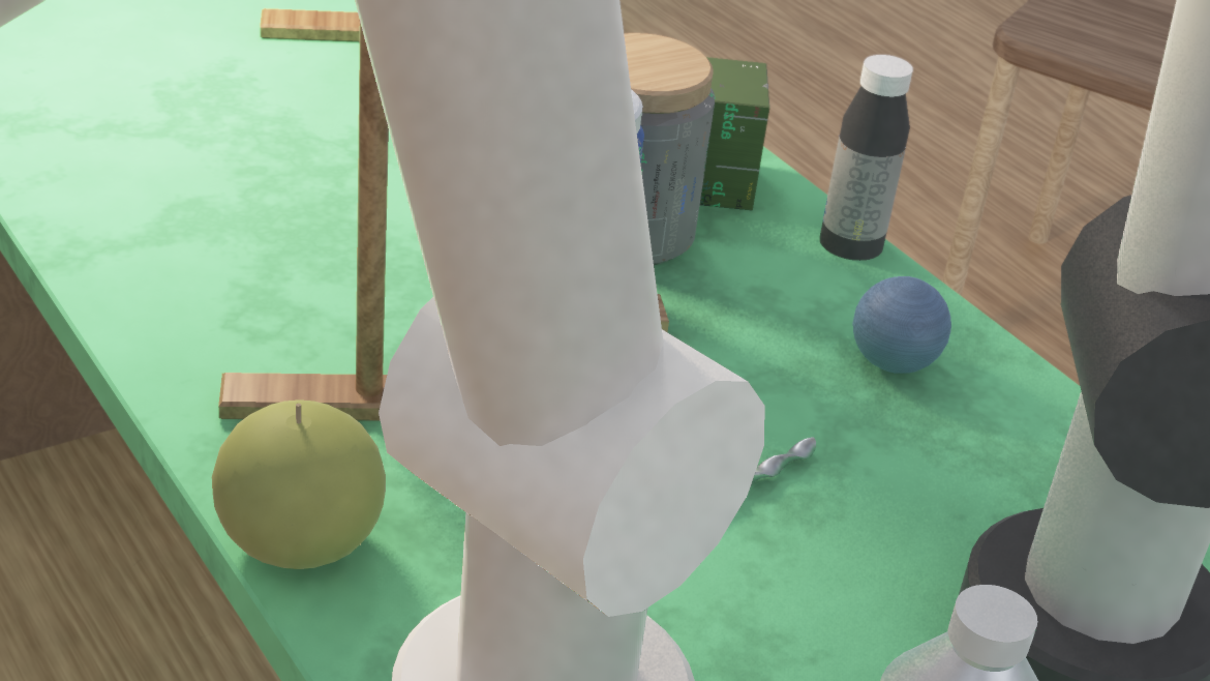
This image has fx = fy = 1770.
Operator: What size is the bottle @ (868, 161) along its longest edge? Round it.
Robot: about 13 cm
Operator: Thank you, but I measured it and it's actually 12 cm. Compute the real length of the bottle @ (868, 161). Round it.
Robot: 12 cm
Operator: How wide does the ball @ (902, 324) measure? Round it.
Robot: about 5 cm
